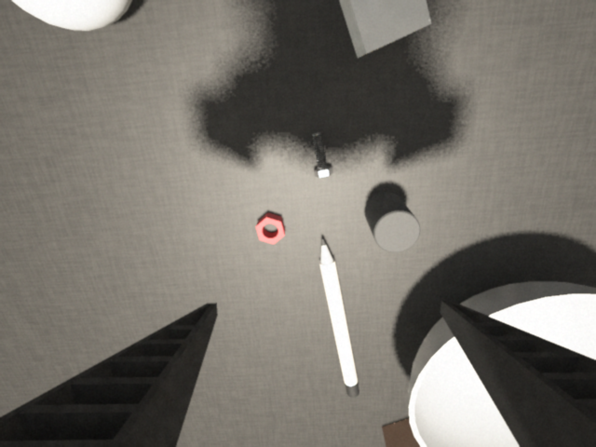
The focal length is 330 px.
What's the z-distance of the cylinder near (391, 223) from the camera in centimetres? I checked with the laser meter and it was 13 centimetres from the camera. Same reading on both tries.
13
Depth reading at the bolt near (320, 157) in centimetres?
14.1
